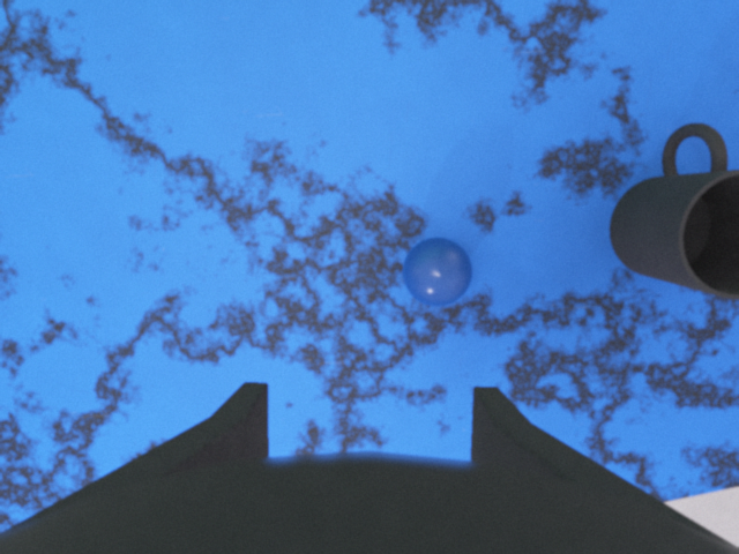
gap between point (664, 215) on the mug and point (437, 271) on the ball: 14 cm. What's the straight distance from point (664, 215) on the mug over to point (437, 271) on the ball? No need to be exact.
14 cm.
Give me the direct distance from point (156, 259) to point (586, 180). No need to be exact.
Approximately 32 cm.
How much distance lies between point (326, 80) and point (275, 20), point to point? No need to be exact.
Approximately 5 cm.
